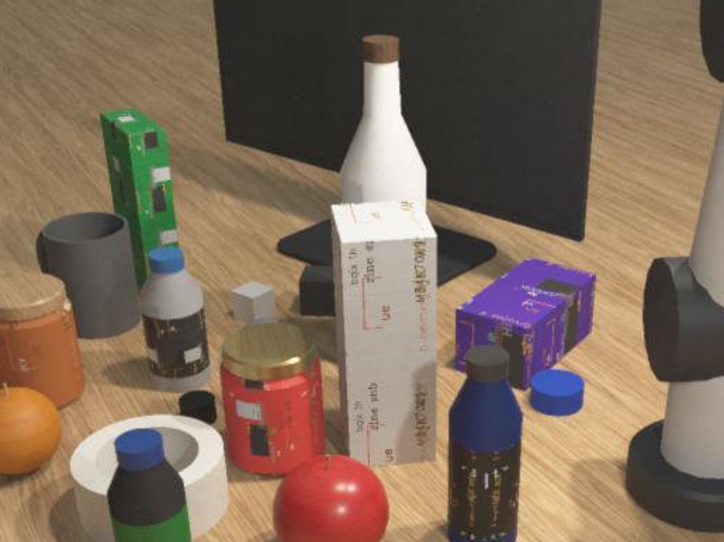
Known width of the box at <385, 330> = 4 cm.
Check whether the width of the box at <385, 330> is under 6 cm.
Yes
